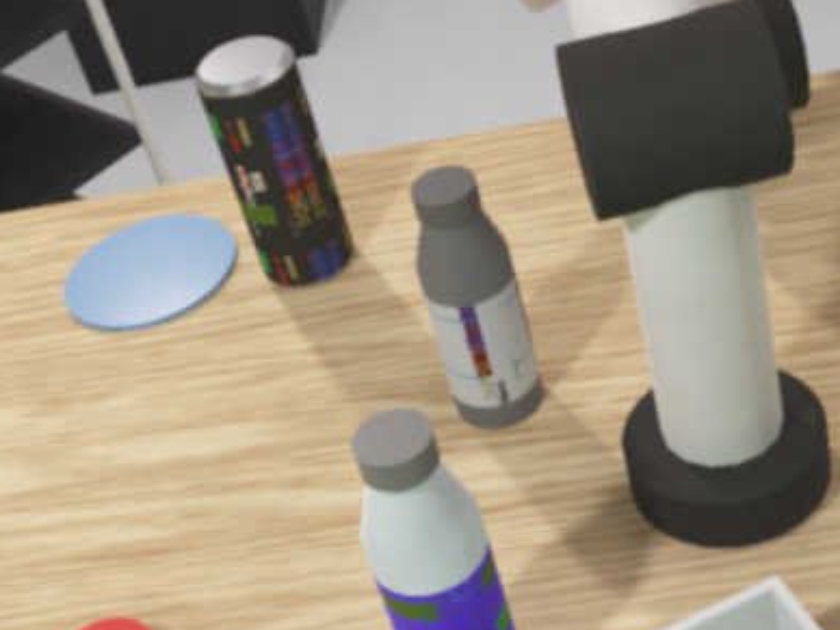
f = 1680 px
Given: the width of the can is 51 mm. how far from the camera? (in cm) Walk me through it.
True size = 5.1 cm (given)
Opposite edges: (231, 178), (323, 147)
Size in the image = √((323 − 231)² + (178 − 147)²) = 97 px
Distance from the camera = focal length × true size ÷ size in the image = 1680 × 5.1 ÷ 97 = 88.3 cm
